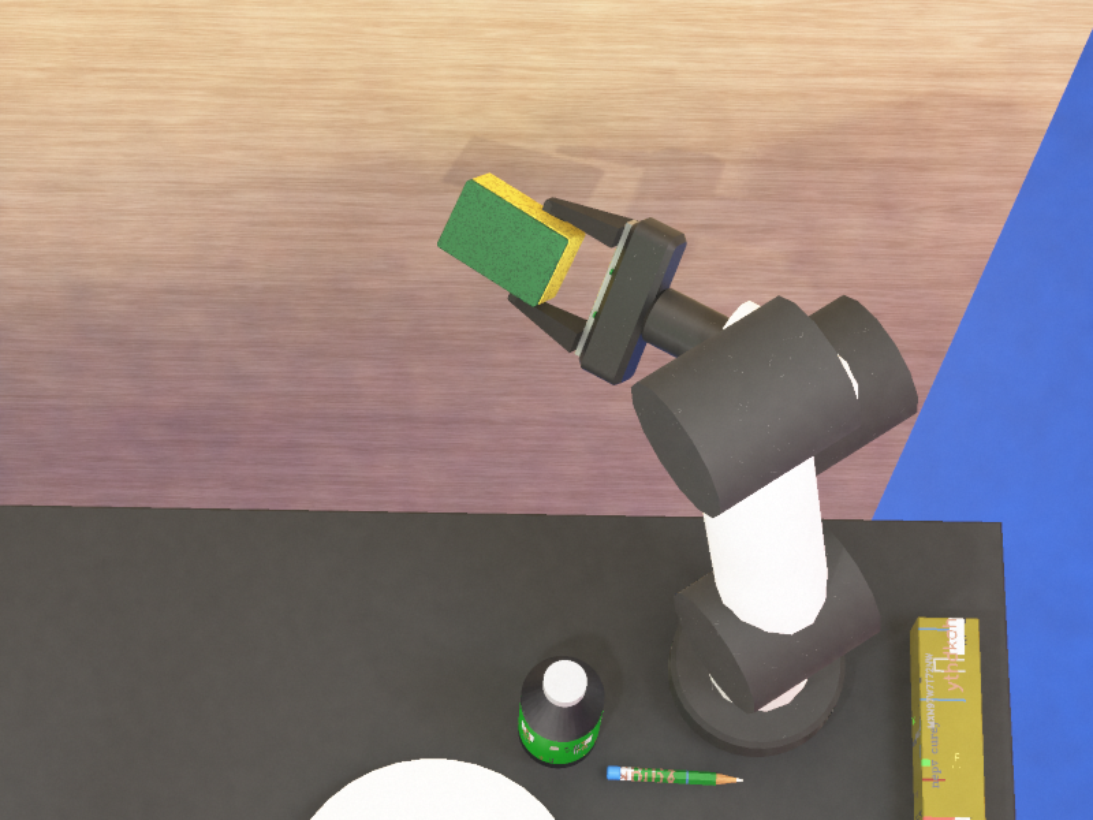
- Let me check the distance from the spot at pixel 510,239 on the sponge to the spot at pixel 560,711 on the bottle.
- 1.1 feet
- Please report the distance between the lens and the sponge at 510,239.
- 6.7 feet
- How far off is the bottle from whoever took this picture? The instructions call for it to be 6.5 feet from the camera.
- 6.6 feet
